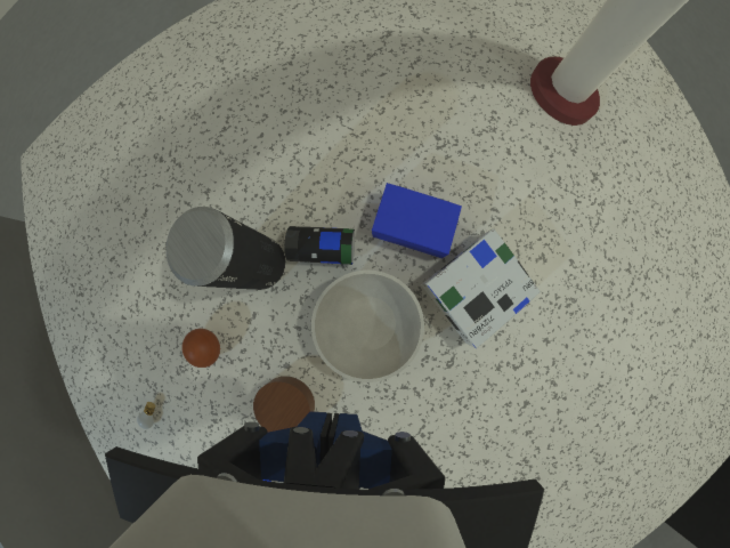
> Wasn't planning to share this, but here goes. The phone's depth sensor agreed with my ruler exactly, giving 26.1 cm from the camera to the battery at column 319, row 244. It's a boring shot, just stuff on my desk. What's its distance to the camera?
26.1 cm
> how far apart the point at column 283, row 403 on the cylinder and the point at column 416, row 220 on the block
17.6 cm
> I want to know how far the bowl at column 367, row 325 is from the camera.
28 cm
